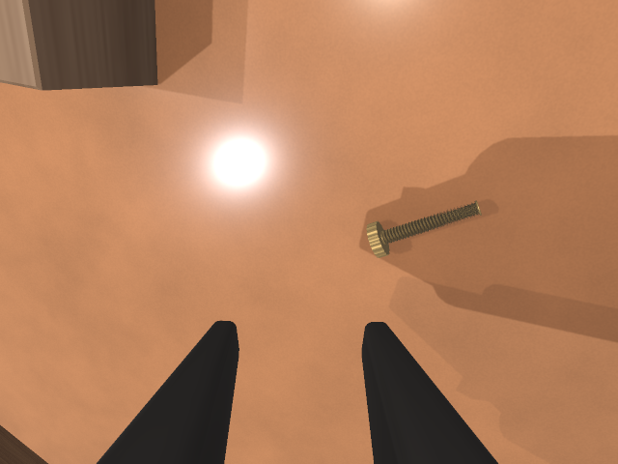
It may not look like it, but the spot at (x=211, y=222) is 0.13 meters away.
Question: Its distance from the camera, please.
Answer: The camera is 0.13 meters from the spot at (x=211, y=222).

